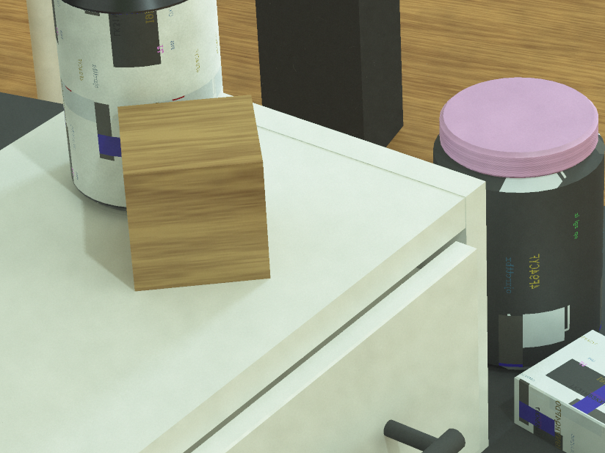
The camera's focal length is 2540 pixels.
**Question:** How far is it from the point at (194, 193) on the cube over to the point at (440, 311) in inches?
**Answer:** ~5.4 inches

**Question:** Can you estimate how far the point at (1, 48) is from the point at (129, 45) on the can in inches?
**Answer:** ~75 inches

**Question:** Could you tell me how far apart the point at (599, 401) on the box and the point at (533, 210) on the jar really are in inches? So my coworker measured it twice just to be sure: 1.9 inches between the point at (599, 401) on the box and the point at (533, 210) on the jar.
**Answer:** 1.9 inches

